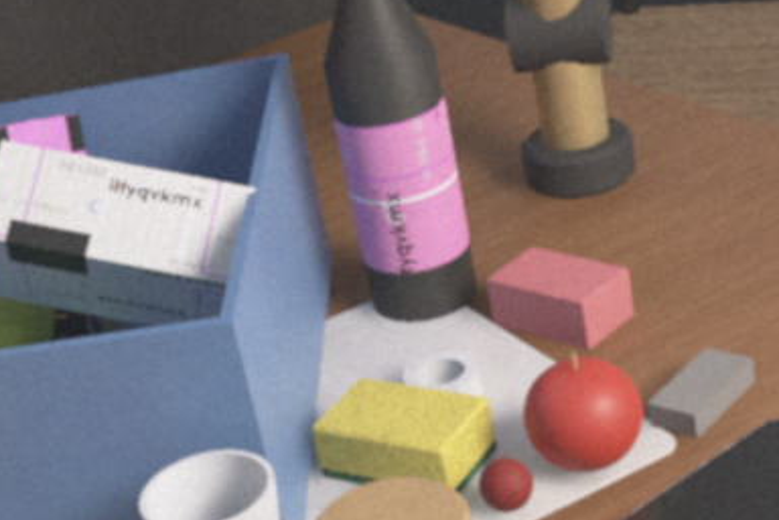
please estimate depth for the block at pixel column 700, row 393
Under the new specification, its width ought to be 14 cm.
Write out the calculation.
Real size ≈ 3.5 cm
Opposite edges: (681, 372), (721, 412)
Apparent size = sqrt((721 - 681)^2 + (412 - 372)^2) = 57 px
Focal length ≈ 1680 px
Distance from the camera = focal length * real size / apparent size = 1680 * 3.5 / 57 = 103.2 cm
